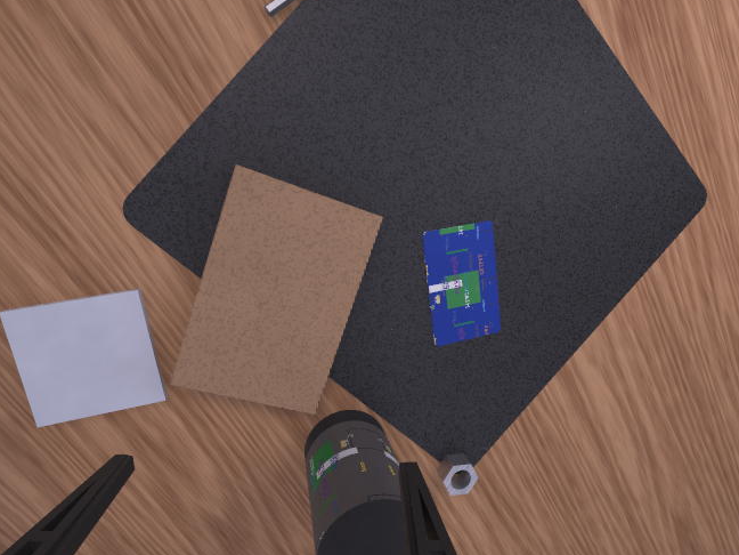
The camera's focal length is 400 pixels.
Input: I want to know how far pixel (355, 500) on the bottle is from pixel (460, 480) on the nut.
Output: 146 mm
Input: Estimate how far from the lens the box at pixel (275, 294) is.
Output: 236 mm
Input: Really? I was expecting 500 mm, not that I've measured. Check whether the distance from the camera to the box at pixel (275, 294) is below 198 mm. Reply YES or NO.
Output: NO
